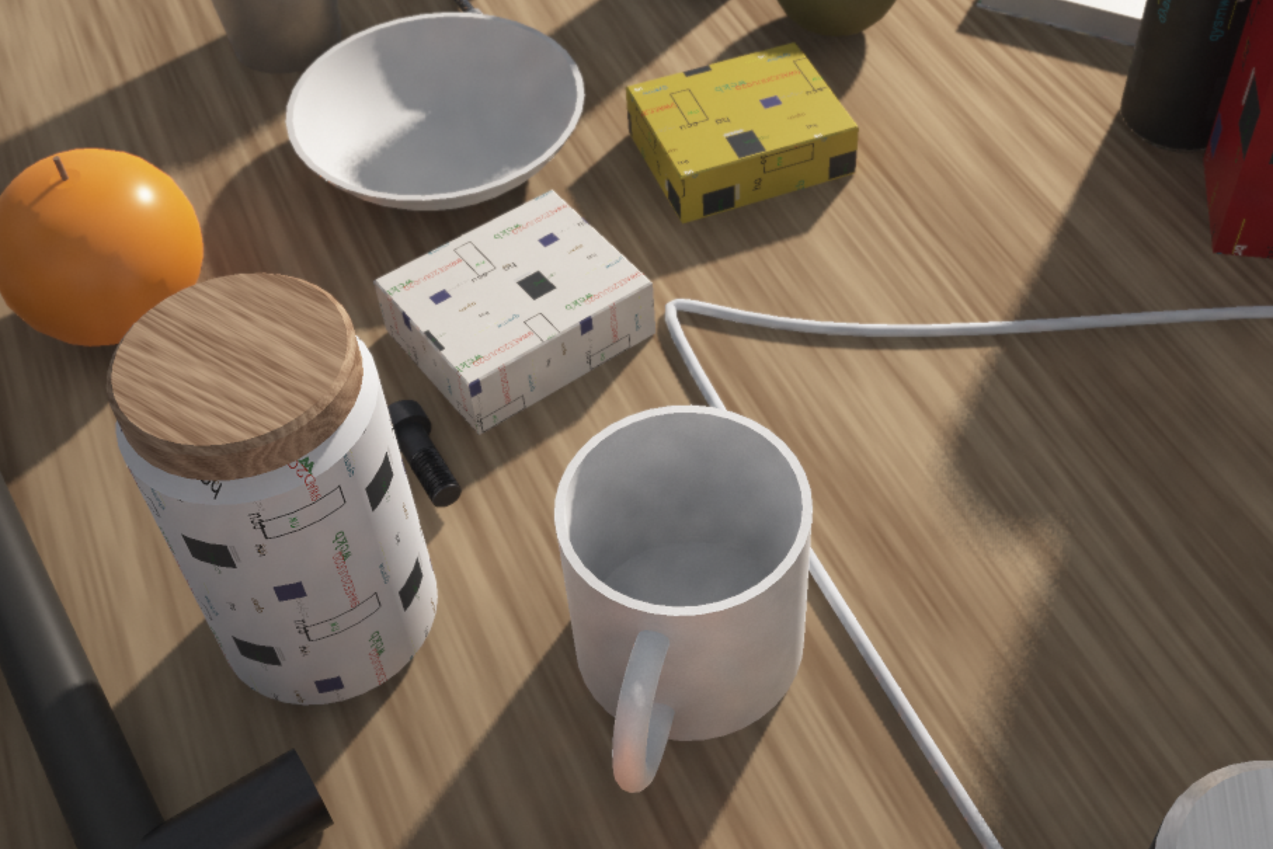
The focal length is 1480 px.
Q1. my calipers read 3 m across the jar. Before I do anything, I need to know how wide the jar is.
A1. 3 m can't be right. It looks like about 3 inches.

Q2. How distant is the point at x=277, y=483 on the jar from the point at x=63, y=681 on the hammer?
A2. 5 inches

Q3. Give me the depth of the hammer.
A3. 19 inches

